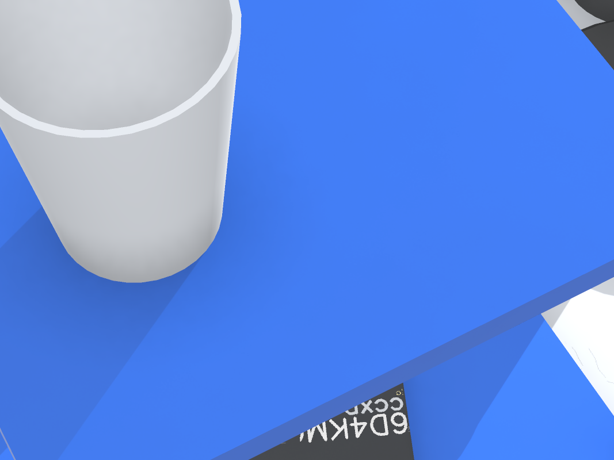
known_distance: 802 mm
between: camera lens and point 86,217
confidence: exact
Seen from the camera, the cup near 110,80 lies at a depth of 866 mm.
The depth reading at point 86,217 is 802 mm.
